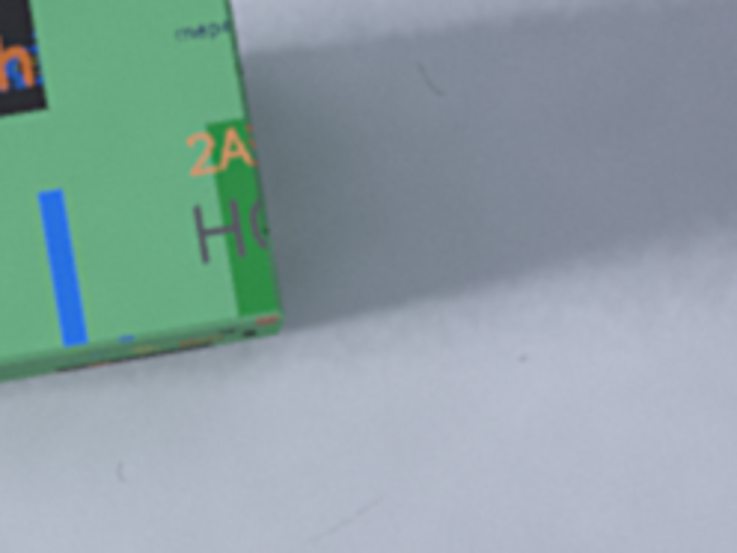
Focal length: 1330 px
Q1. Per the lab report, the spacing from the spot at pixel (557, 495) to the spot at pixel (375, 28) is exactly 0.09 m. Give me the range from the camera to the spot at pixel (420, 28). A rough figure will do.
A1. 0.24 m from the camera.

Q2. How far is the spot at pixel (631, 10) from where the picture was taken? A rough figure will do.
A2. It's 0.25 m away.

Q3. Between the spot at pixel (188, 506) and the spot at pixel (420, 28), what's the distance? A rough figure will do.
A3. It comes to 0.1 m.

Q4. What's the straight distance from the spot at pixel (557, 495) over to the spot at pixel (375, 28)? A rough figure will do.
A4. According to the information above, 0.09 m.

